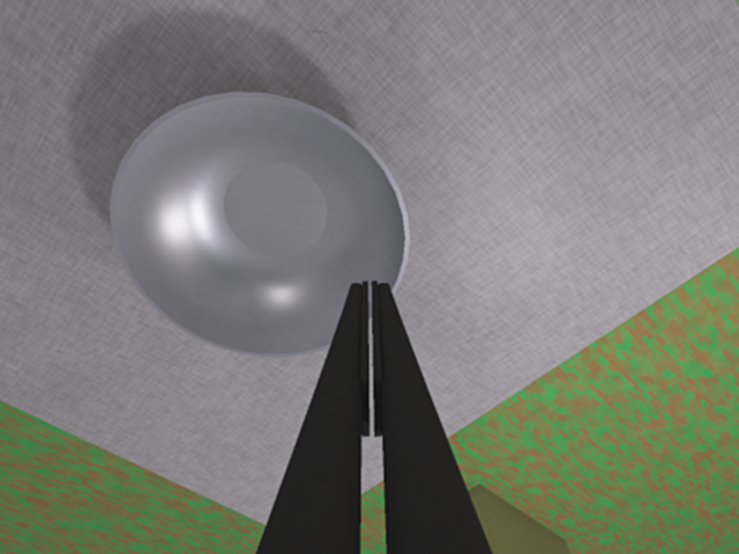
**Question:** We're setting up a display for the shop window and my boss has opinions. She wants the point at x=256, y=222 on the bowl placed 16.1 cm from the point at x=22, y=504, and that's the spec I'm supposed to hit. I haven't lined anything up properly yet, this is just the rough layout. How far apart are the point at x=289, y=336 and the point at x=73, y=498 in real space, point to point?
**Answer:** around 198.4 cm

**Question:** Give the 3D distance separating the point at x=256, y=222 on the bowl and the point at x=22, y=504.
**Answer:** around 215.3 cm

